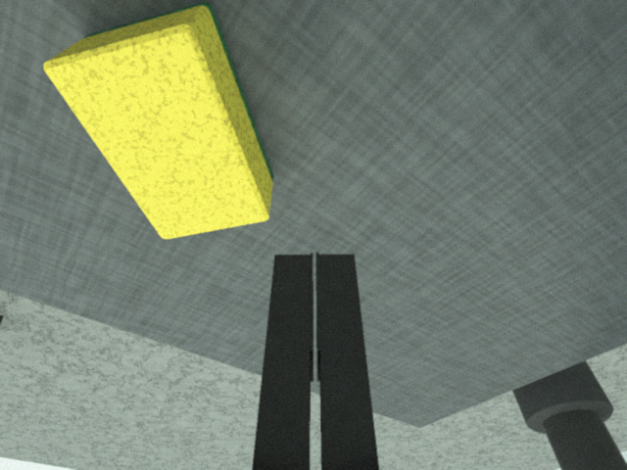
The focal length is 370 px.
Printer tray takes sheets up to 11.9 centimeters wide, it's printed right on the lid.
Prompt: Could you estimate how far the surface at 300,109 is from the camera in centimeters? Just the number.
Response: 18.8

